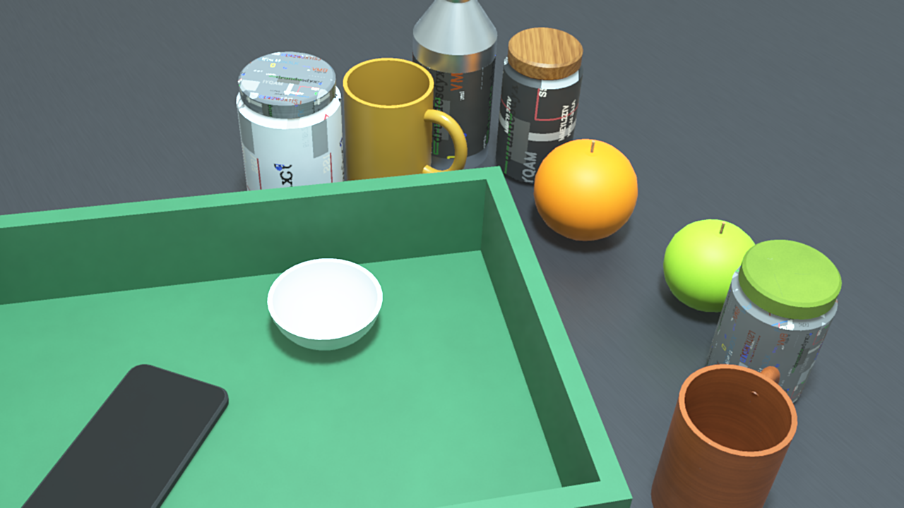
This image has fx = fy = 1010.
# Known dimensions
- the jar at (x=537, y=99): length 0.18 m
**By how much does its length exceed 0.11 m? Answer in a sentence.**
It works out to 0.07 m.

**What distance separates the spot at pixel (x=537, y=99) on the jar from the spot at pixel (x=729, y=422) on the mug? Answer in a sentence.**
As the crow flies, the spot at pixel (x=537, y=99) on the jar to the spot at pixel (x=729, y=422) on the mug is 0.427 m.

